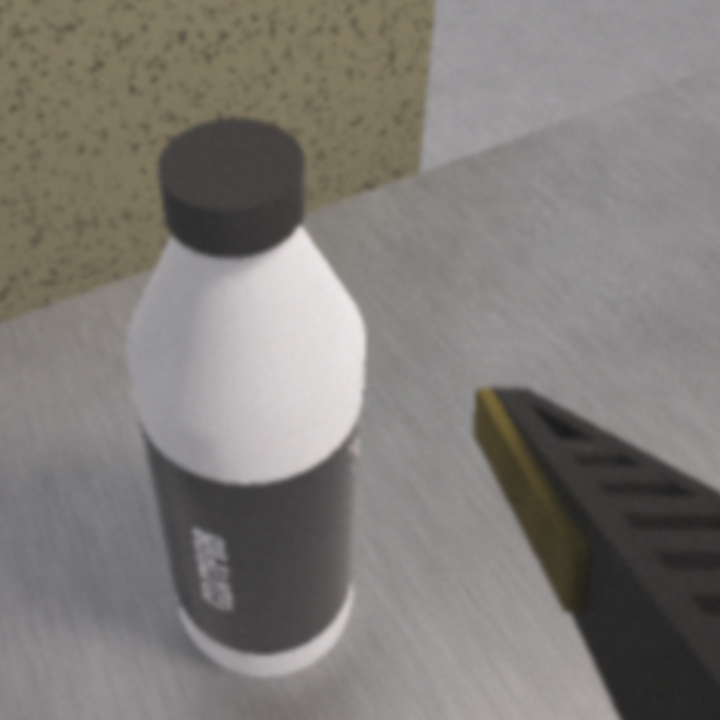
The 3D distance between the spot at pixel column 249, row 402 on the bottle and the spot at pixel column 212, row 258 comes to 3.4 centimeters.
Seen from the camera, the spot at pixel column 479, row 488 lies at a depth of 34.1 centimeters.
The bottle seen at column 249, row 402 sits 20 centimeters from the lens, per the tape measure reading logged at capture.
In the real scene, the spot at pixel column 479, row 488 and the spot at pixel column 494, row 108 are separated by 143.2 centimeters, point to point.
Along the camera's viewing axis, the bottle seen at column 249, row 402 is 20 centimeters out.
